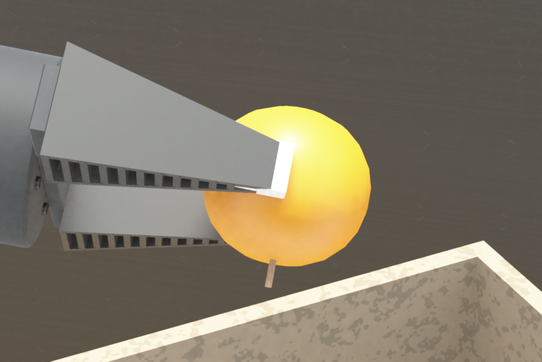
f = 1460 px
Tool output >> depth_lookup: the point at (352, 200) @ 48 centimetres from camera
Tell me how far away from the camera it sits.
48 centimetres

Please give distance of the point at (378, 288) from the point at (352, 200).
about 12 centimetres

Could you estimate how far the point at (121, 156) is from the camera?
about 44.4 centimetres

